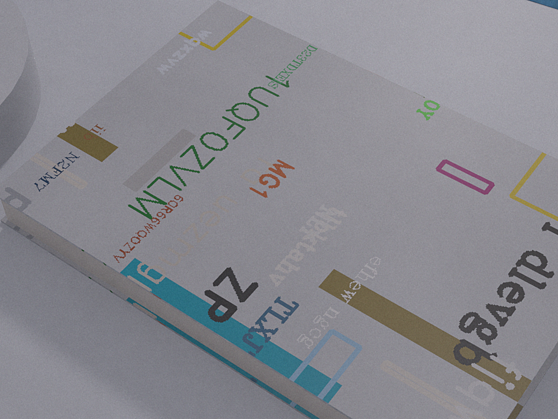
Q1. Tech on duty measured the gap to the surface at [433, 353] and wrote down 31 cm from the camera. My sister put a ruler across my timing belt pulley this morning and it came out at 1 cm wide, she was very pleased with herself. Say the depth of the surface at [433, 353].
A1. 31 cm

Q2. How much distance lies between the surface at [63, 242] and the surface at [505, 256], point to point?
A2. roughly 14.4 cm

